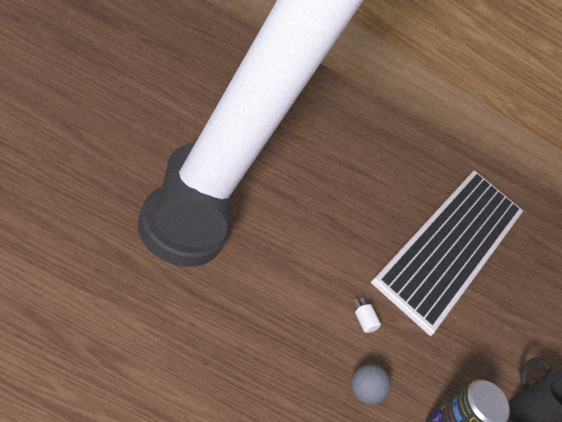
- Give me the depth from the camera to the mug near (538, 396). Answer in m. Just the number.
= 1.027
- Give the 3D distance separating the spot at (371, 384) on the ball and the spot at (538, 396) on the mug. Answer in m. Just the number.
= 0.274
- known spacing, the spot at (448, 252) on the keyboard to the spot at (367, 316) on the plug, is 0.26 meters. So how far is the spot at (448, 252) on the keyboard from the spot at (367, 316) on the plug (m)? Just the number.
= 0.26
